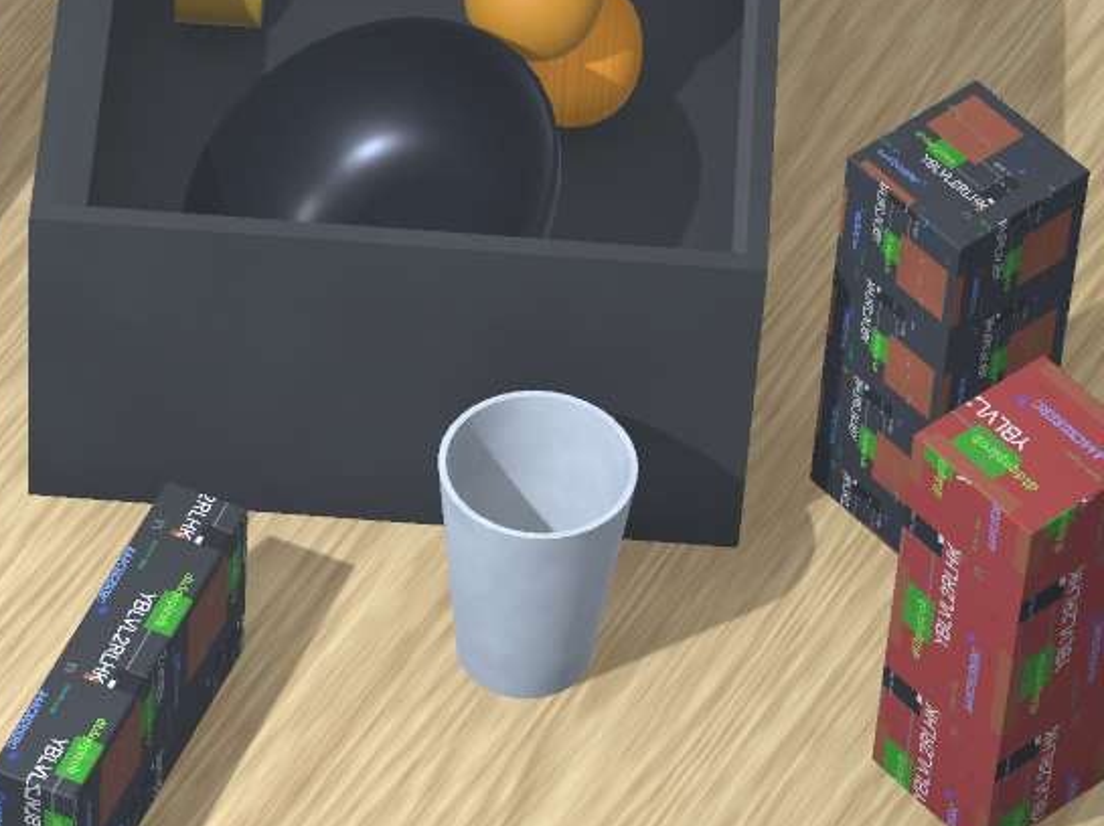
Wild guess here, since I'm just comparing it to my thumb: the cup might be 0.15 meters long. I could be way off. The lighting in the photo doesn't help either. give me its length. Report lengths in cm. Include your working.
Distance from the camera: about 311.6 cm
Endpoints: (537, 391), (537, 697)
Size in pixels = 697 - 391 = 306 px
Focal length: about 7590 px
True size = distance from the camera * size in pixels / focal length = 311.6 * 306 / 7590 = 12.6 cm
